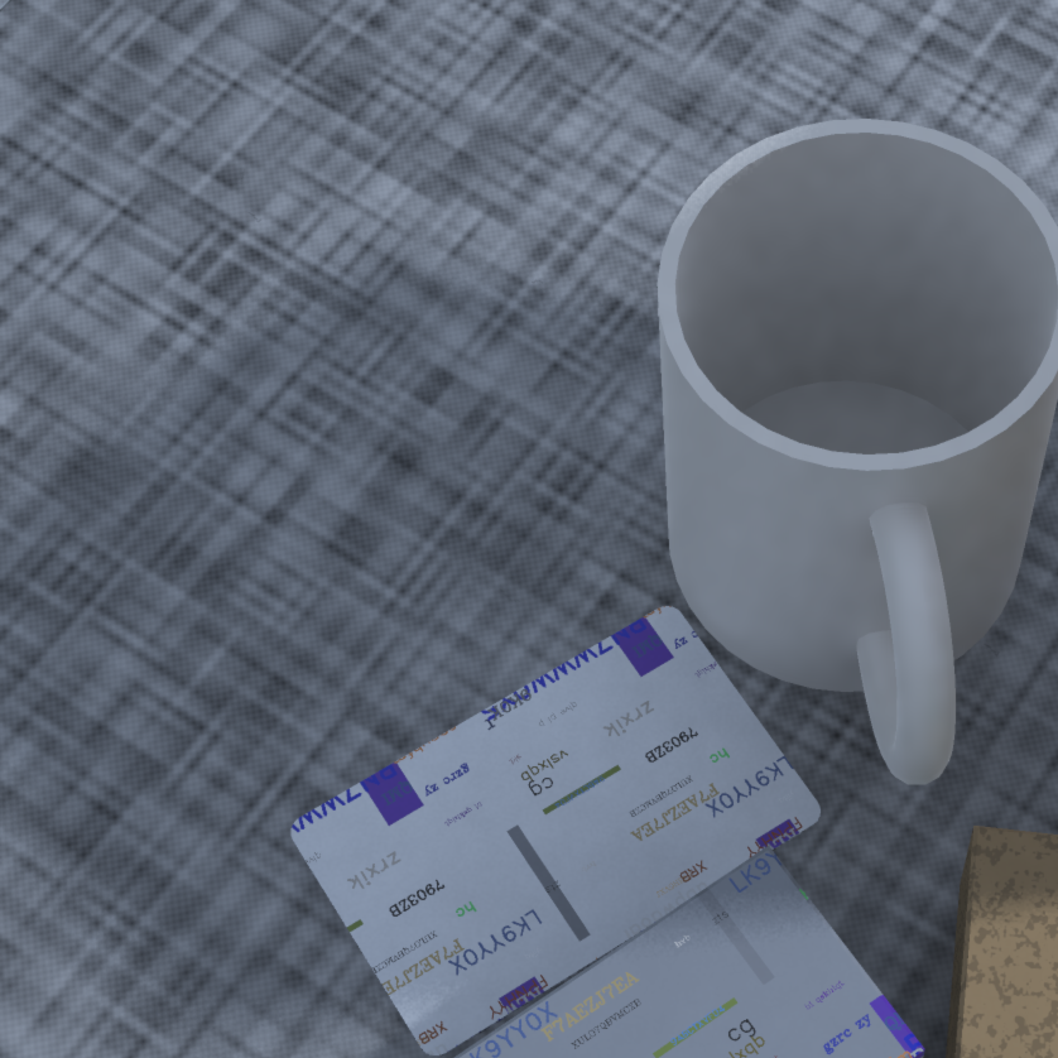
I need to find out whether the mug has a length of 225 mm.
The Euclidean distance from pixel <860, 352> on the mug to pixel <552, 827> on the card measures 113 mm.
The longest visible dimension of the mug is 110 mm.
